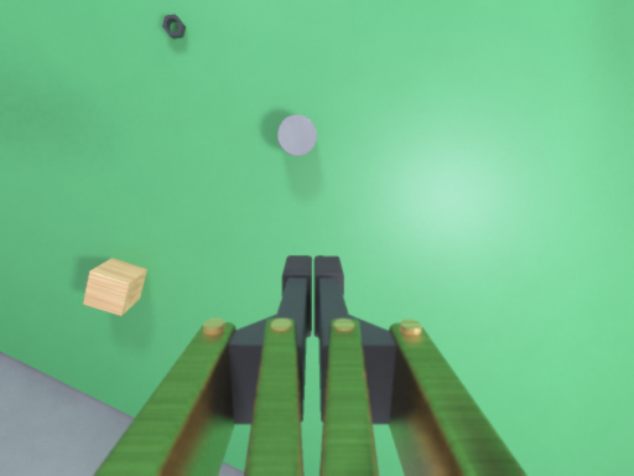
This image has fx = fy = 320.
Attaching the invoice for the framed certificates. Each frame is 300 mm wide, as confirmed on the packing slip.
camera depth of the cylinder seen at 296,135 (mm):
348
